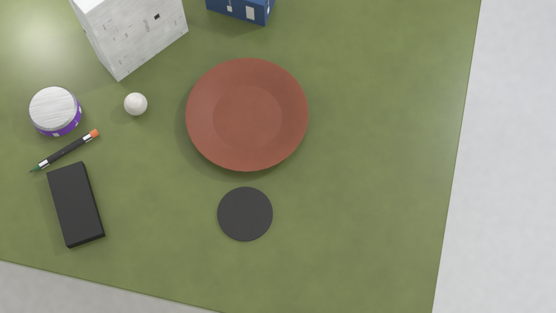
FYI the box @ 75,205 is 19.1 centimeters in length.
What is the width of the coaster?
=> about 13 centimeters
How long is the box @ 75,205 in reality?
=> 19.1 centimeters
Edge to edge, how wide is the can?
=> about 11.6 centimeters
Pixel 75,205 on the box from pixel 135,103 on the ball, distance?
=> about 27.6 centimeters
